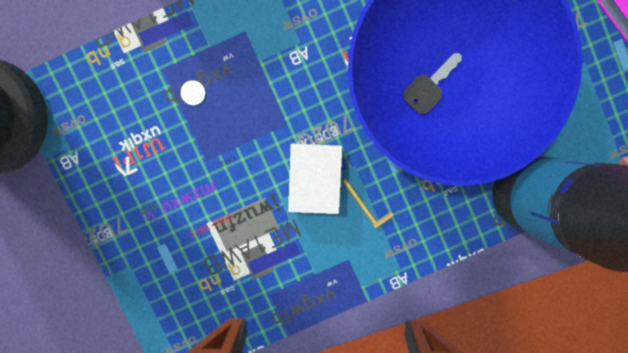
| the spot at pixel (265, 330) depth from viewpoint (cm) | 36.3 |
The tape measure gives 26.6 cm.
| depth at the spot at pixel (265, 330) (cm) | 26.6 |
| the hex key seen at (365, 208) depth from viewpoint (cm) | 25.7 |
